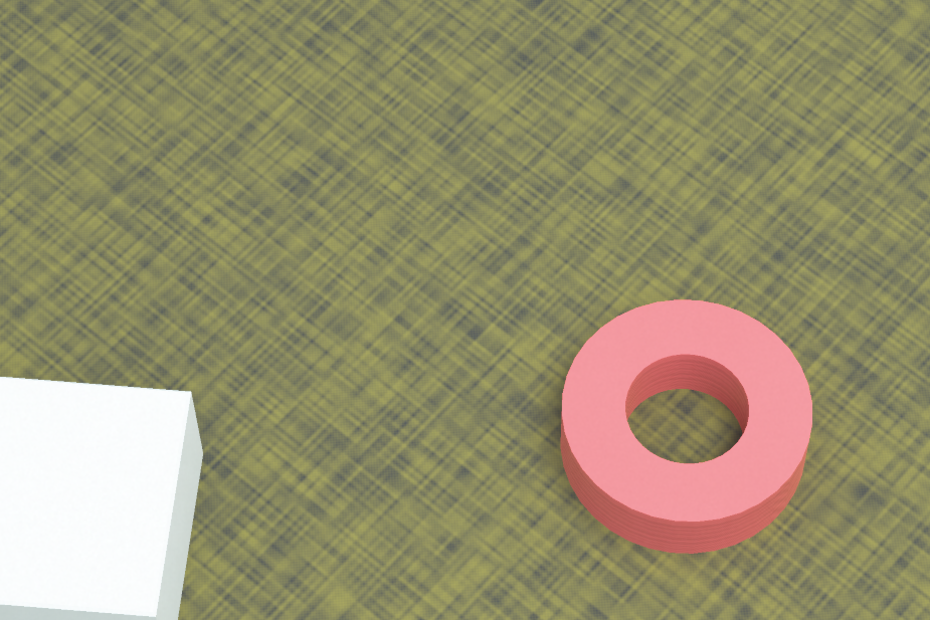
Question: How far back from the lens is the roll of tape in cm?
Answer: 77

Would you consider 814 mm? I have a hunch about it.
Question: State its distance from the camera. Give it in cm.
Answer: 77

